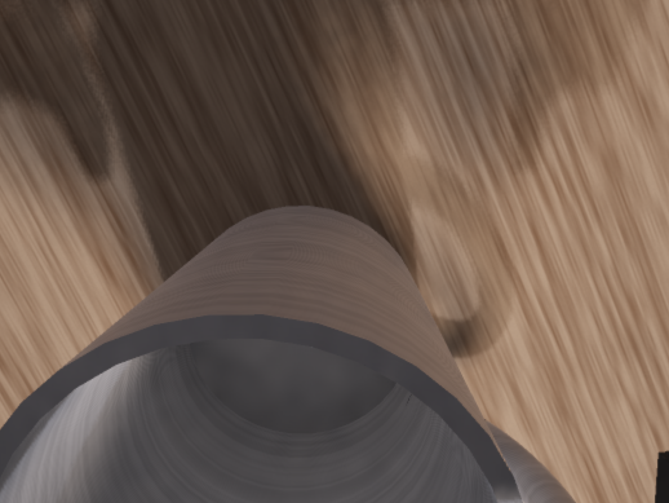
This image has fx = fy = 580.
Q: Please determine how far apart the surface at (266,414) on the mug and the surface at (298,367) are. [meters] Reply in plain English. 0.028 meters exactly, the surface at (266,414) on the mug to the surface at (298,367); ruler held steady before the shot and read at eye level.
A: The straight-line distance between the surface at (266,414) on the mug and the surface at (298,367) is 0.028 meters.
